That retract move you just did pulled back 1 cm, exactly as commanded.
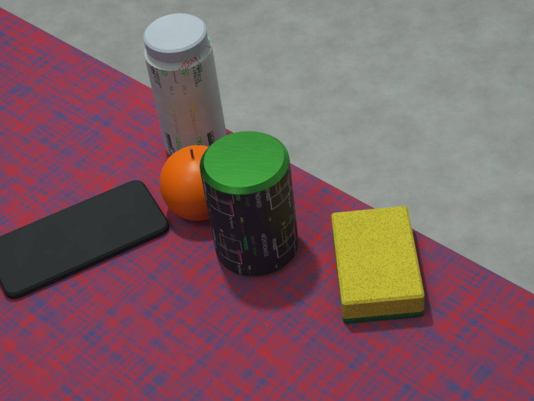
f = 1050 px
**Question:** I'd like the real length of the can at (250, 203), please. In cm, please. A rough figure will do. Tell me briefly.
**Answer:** The true length of the can at (250, 203), not its pixel size, is 13 cm.

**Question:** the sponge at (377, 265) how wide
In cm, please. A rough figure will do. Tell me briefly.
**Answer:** The sponge at (377, 265) has a width of 7 cm.

